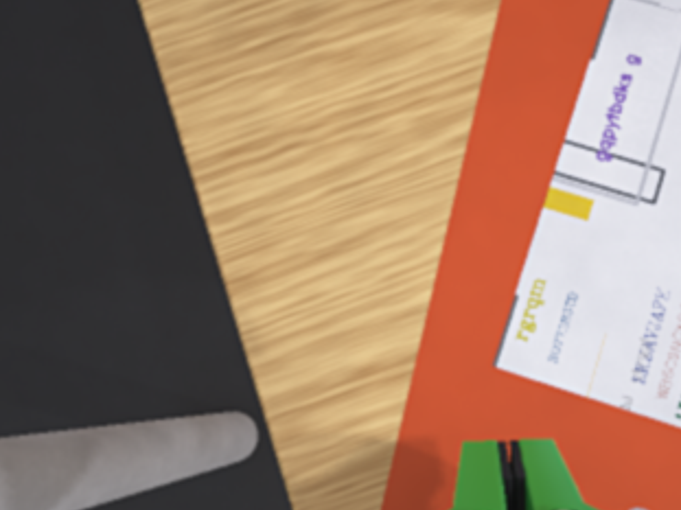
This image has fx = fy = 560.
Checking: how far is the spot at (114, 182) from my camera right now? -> 125.6 centimeters
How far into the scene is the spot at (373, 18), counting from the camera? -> 26.8 centimeters
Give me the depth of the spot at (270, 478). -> 103.8 centimeters
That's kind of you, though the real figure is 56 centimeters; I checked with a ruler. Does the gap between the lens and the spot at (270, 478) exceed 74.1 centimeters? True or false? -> False
